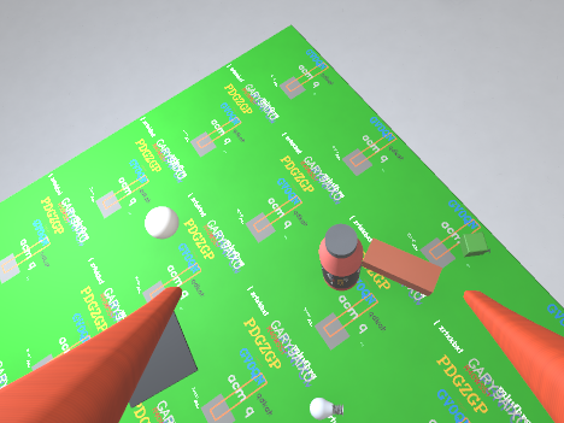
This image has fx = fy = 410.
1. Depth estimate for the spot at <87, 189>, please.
Approx. 604 millimetres.
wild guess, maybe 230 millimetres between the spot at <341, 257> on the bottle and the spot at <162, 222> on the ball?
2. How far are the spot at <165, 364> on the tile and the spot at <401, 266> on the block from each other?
Approx. 301 millimetres.
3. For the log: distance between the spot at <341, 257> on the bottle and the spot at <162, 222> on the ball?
Approx. 252 millimetres.
